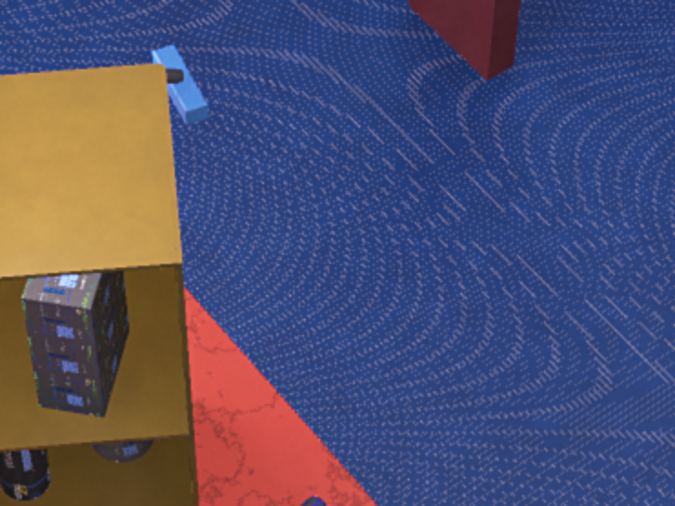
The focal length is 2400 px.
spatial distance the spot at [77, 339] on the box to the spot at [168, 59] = 46 centimeters
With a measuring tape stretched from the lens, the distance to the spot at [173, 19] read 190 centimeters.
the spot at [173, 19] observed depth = 190 centimeters
